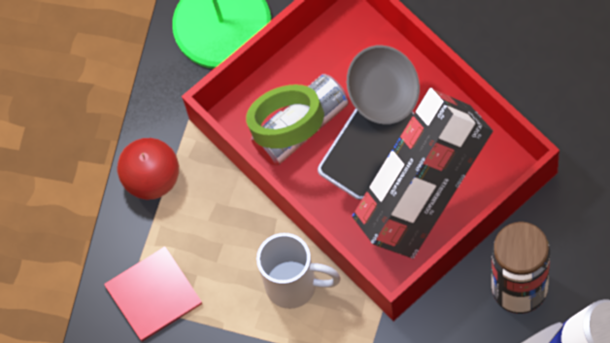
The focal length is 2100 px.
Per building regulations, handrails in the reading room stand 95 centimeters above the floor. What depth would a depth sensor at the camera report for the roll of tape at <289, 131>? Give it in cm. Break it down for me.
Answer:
Physical size: about 9.8 cm
Endpoints: (250, 130), (320, 102)
Apparent size = sqrt((320 - 250)^2 + (130 - 102)^2) = 75 px
Distance from the camera = focal length * physical size / apparent size = 2100 * 9.8 / 75 = 274.4 cm
